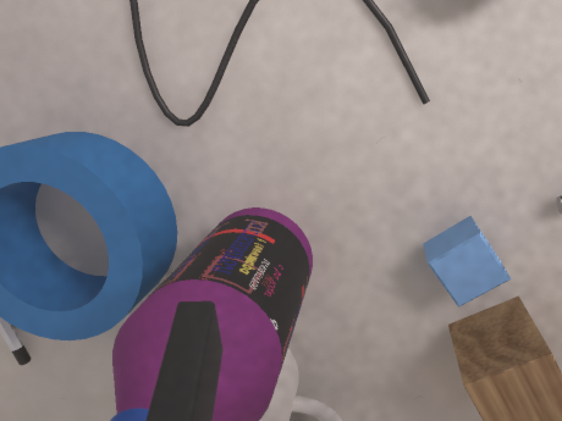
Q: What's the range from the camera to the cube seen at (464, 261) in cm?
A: 24.8 cm
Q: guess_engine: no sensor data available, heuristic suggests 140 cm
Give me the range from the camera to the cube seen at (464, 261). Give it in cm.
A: 24.8 cm
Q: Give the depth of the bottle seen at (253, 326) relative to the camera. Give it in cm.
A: 18.5 cm
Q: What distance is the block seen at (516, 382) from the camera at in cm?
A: 23 cm
